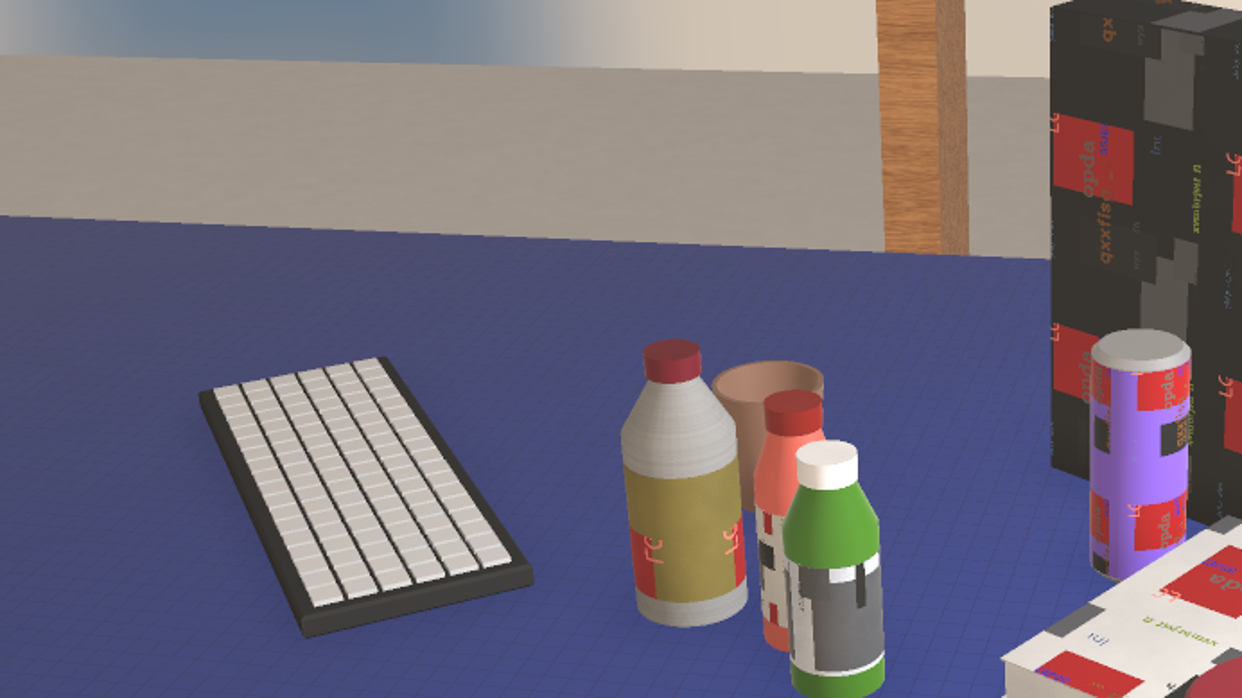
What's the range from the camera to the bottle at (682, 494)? That's 113 cm.
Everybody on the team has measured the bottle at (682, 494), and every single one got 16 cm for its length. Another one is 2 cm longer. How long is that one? That comes to 18 cm.
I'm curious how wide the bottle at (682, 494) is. 6 cm wide.
